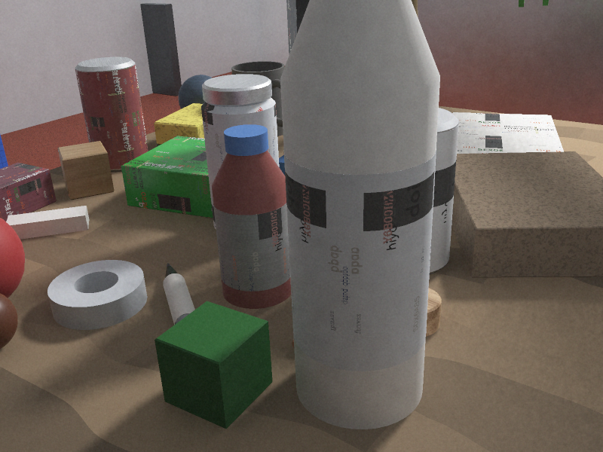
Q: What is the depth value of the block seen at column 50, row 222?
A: 58.6 cm
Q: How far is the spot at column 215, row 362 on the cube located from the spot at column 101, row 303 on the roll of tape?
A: 14.4 cm
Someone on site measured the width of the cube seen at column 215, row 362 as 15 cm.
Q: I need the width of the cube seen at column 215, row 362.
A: 15 cm
